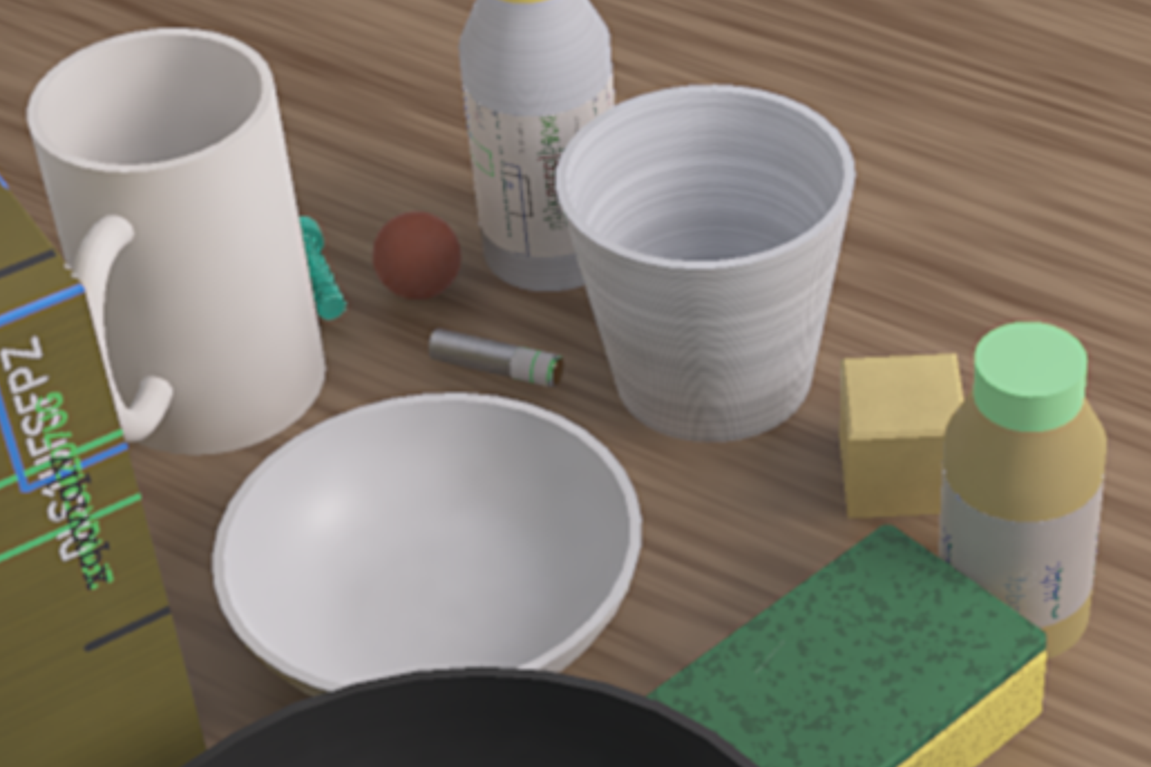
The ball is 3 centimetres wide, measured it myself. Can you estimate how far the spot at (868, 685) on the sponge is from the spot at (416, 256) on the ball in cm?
25.5
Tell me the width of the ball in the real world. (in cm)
3
